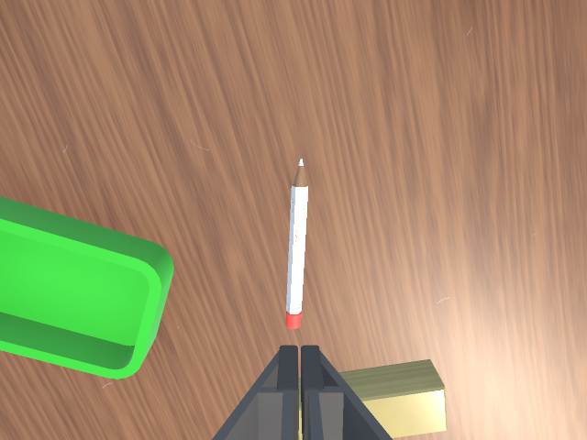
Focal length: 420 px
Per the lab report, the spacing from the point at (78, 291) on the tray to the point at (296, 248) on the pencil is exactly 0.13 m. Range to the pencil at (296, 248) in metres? 0.23 m
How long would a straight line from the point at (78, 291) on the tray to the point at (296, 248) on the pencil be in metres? 0.13 m
